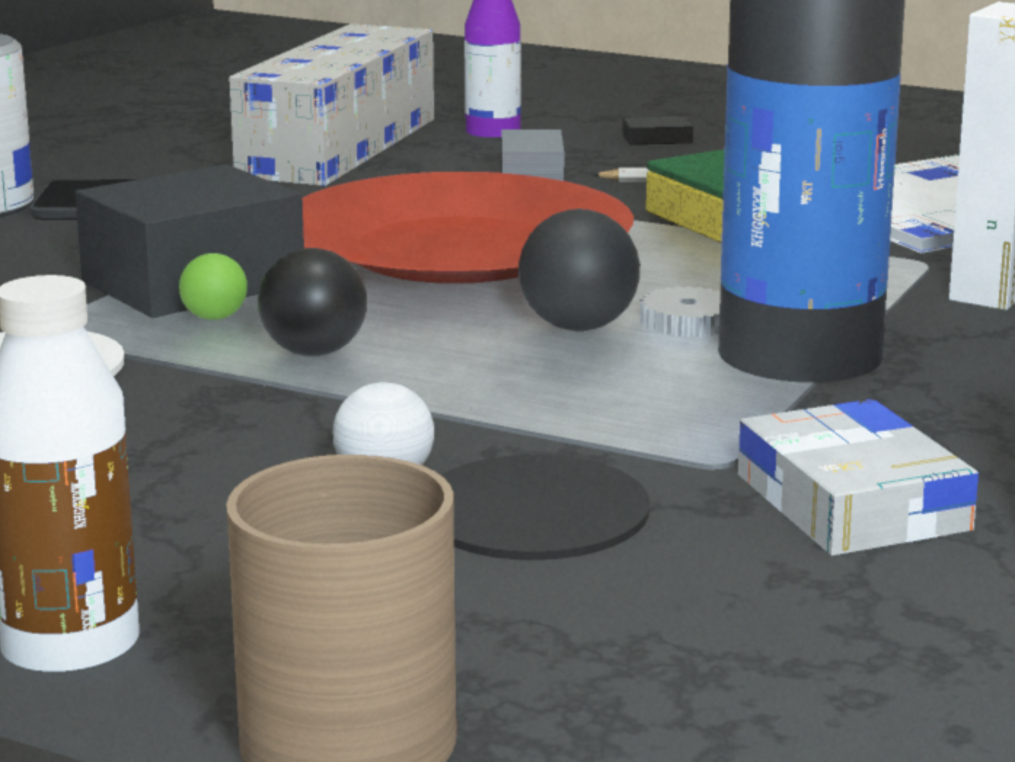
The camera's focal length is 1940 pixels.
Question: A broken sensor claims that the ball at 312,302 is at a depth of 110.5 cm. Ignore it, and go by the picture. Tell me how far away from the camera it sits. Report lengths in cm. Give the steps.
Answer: Real size ≈ 5.5 cm
Edges: (258, 302), (366, 302)
Size in the image = 366 - 258 = 108 px
Depth = focal length × real size / size in the image = 1940 × 5.5 / 108 = 98.8 cm
